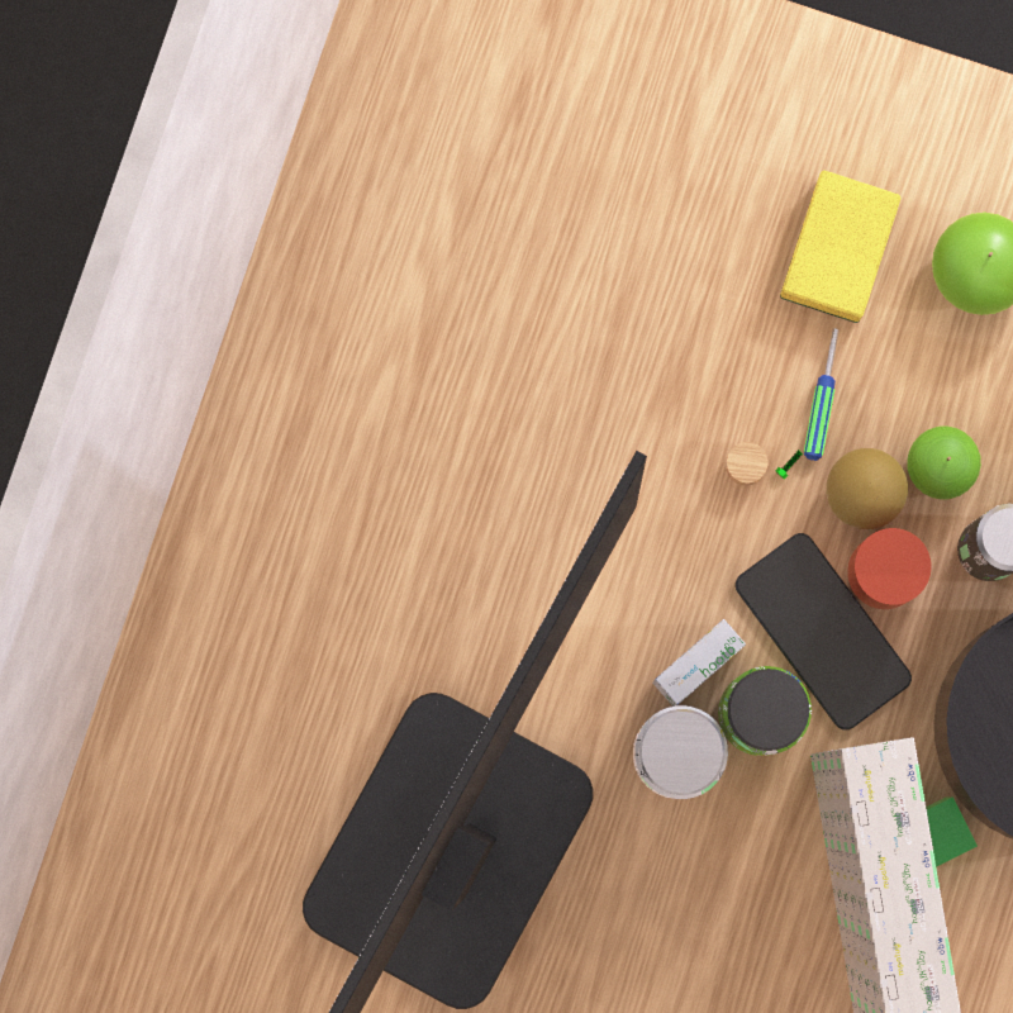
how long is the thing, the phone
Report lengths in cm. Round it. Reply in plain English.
Estimated 16 cm.
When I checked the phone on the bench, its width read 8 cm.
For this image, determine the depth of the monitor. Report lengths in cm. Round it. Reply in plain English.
272 cm from the camera.
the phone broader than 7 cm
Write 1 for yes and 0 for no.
1
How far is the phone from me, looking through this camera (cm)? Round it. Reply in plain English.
It's 274 cm away.
